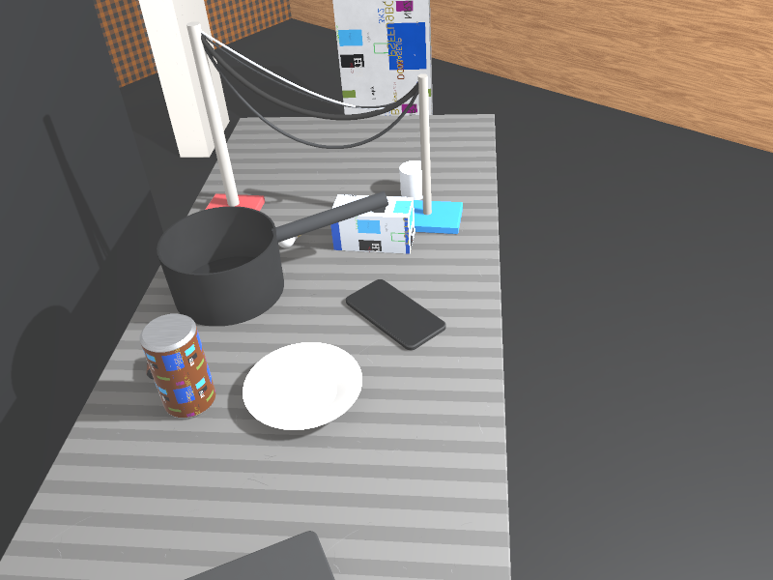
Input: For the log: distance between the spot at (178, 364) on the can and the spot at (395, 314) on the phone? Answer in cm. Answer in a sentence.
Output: It comes to 31.5 centimetres.
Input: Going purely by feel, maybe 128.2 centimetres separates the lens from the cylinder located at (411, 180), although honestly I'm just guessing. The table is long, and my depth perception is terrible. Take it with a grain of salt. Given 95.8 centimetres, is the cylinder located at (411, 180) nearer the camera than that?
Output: No.
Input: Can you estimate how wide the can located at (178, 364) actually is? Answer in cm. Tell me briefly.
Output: Just about 6.4 centimetres.
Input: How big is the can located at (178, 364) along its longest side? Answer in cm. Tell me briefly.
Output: About 13 centimetres.
